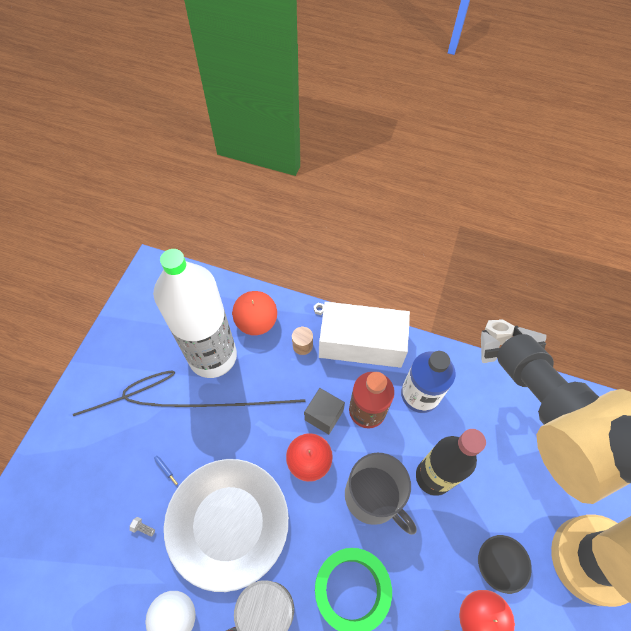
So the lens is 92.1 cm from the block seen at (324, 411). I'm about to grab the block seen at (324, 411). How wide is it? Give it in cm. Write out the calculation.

Depth = 92.1 cm, as given
Edges: (310, 402), (338, 419)
Size in pixels = sqrt((338 - 310)^2 + (419 - 402)^2) = 33 px
Focal length: about 520 px
True size = depth * size in pixels / focal length = 92.1 * 33 / 520 = 5.8 cm
